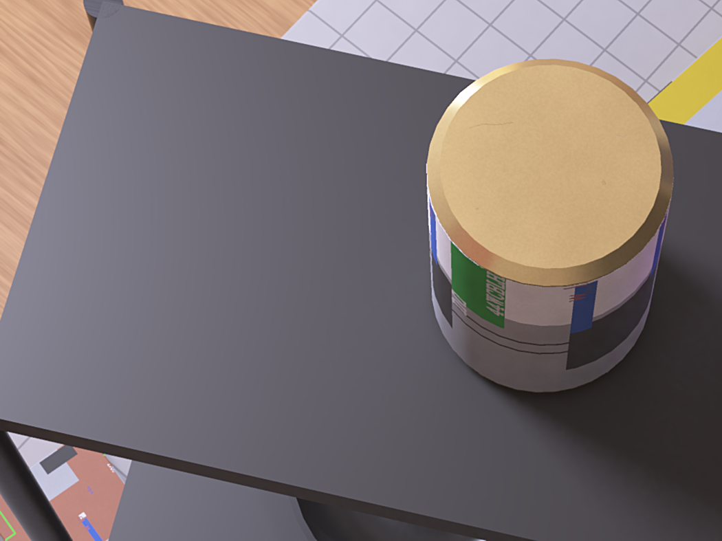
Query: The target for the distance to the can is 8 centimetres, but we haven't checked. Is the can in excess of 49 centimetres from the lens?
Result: Yes.
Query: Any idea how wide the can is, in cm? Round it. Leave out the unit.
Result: 7
